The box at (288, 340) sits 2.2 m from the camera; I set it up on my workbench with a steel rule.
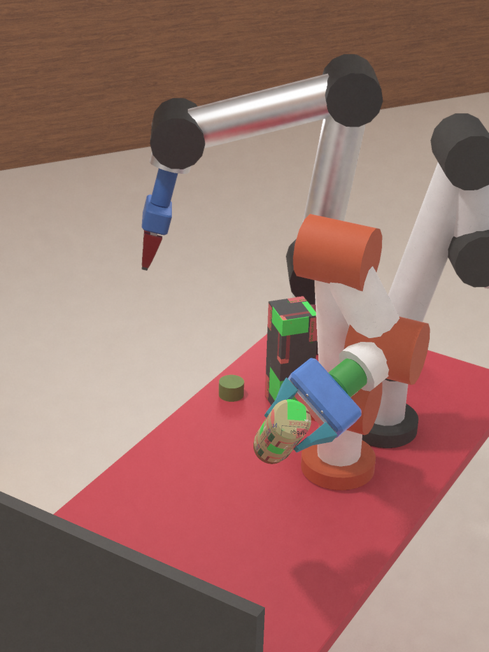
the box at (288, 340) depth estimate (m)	2.2
